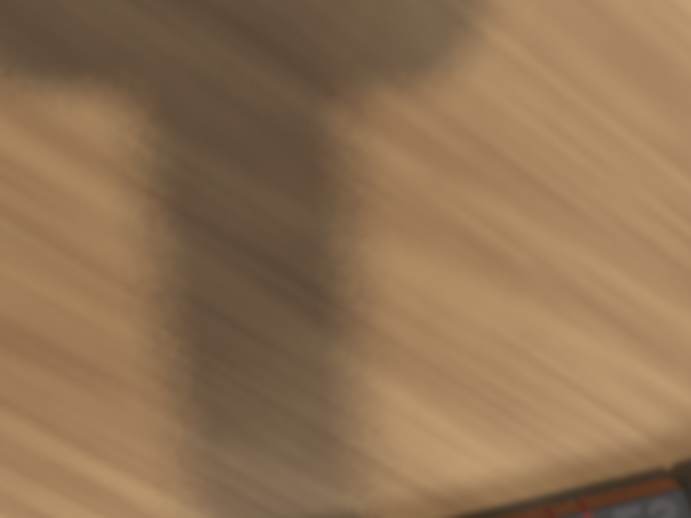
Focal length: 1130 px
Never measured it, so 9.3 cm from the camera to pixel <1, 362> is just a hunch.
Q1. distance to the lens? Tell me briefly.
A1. Depth: 9.4 cm.

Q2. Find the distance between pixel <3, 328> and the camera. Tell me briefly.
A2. Somewhere near 9.2 cm.

